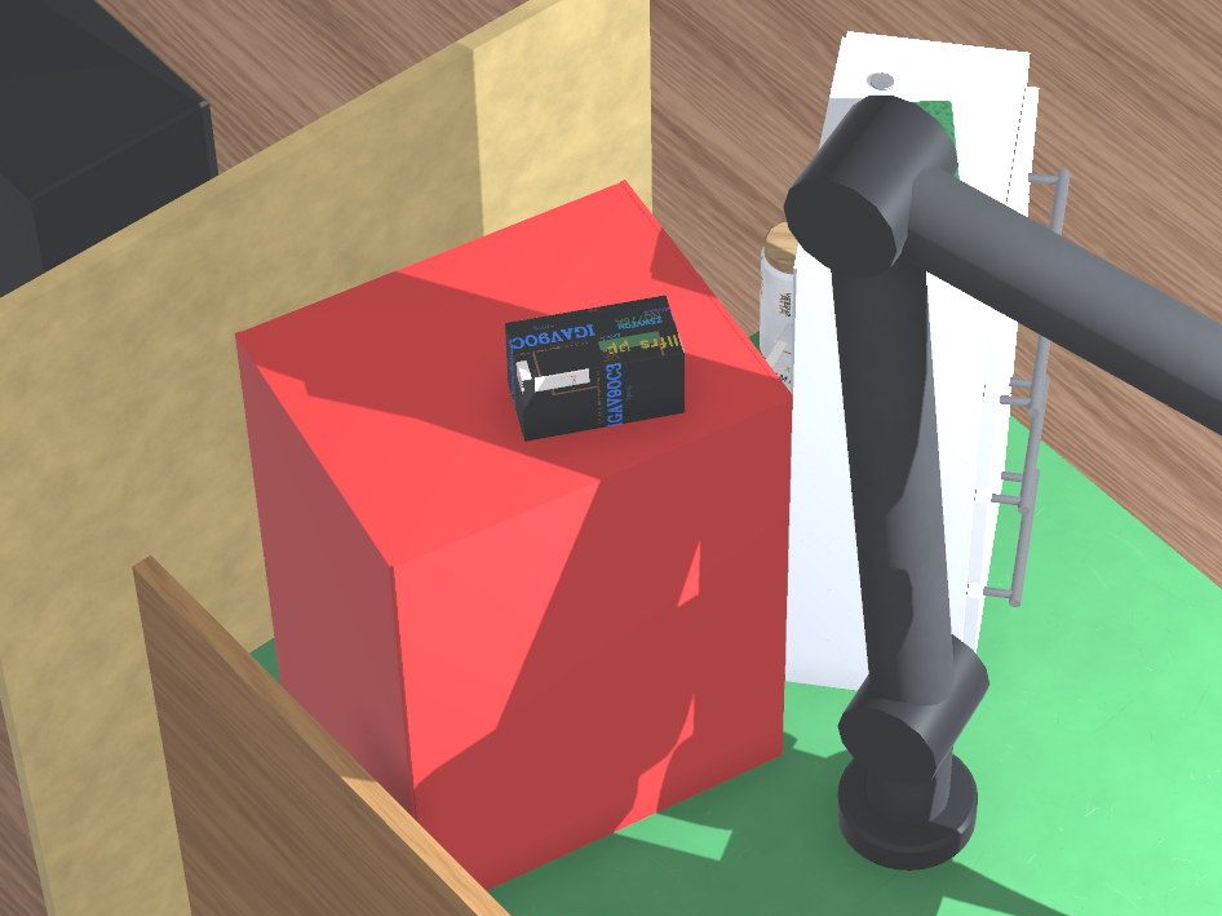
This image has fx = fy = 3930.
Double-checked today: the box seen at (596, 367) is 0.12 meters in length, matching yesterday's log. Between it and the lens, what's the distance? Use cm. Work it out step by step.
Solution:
Real size ~ 12.0 cm (from the question)
Opposite edges: (508, 383), (683, 352)
Apparent size = sqrt((683 - 508)**2 + (383 - 352)**2) = 178 px
Distance = focal length * real size / apparent size = 3930 * 12.0 / 178 = 264.9 cm
